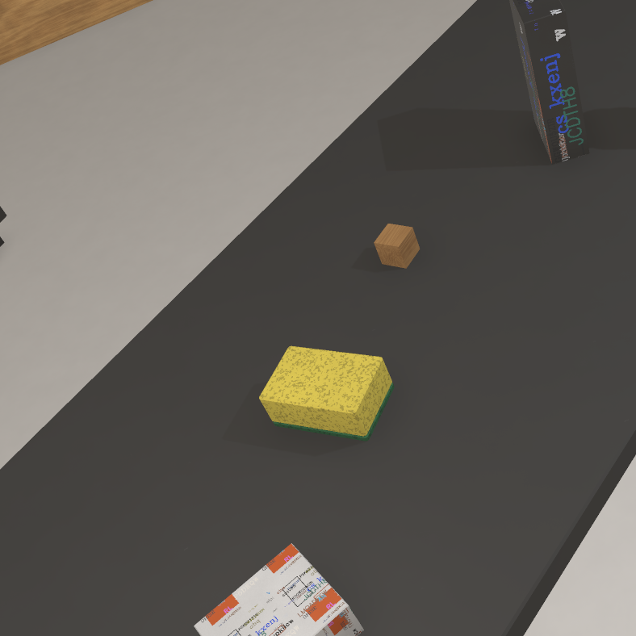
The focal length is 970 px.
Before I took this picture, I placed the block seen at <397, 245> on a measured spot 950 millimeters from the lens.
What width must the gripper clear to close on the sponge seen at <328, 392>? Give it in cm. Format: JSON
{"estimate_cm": 7.2}

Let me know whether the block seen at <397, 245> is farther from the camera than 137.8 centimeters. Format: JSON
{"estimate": false}

